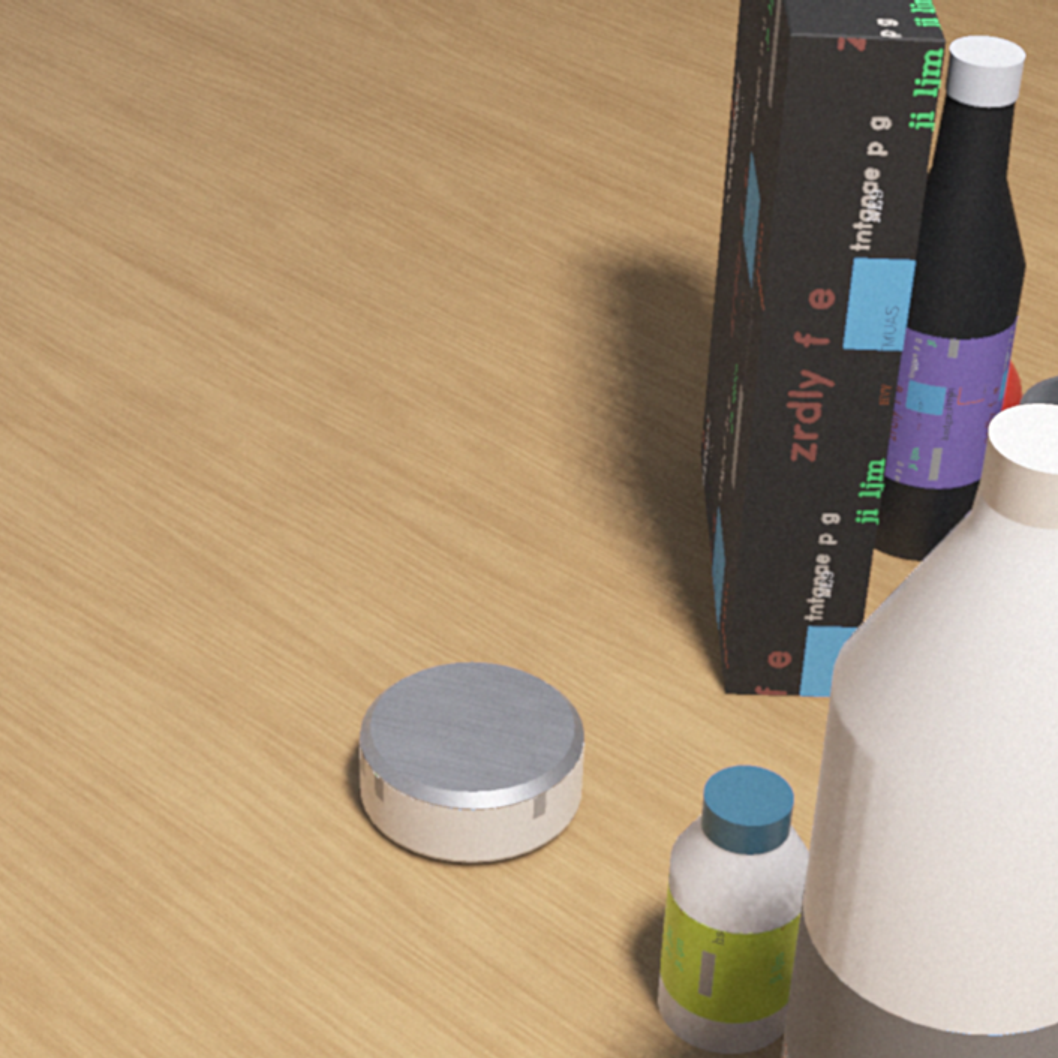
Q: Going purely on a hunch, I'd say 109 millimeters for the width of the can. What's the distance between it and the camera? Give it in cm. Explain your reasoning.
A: Physical size: about 8.2 cm
Edge pixels: (360, 762), (582, 762)
Size in pixels = 582 - 360 = 222 px
Focal length: about 2330 px
Distance = focal length * physical size / size in pixels = 2330 * 8.2 / 222 = 86.1 cm
